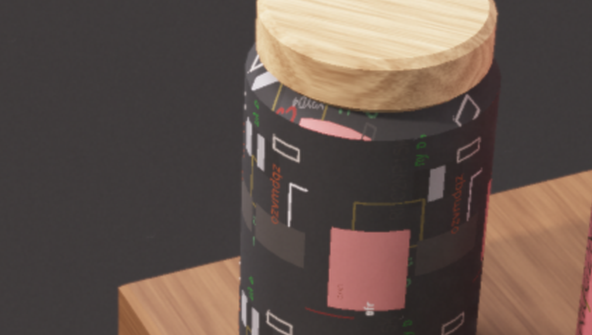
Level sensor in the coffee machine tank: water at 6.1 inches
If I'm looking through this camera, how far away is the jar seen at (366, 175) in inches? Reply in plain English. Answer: Around 23.2 inches.
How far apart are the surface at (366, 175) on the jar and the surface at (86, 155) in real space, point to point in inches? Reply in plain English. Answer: That's roughly 51.9 inches.
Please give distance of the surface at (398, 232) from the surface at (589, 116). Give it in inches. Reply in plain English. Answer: 54.5 inches or so.
